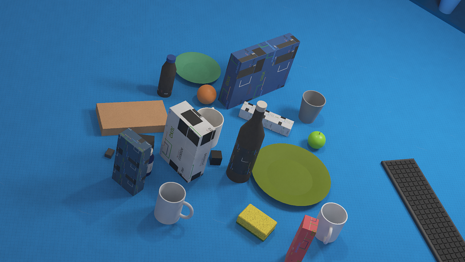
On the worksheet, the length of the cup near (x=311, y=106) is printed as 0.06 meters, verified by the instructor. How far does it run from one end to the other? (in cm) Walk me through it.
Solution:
Physical size = 6.0 cm (given)
So the length is 6.0 cm.
